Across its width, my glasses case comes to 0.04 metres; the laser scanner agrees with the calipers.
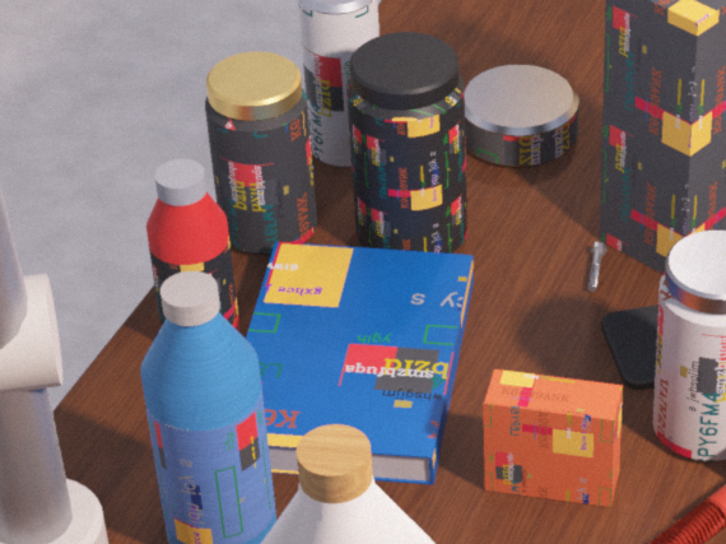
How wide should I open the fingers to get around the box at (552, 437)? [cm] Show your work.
Distance from the camera: about 127.2 cm
Endpoints: (485, 429), (619, 446)
Apparent span = sqrt((619 - 485)^2 + (446 - 429)^2) = 135 px
Focal length: about 2200 px
Actual span = distance from the camera * apparent span / focal length = 127.2 * 135 / 2200 = 7.8 cm
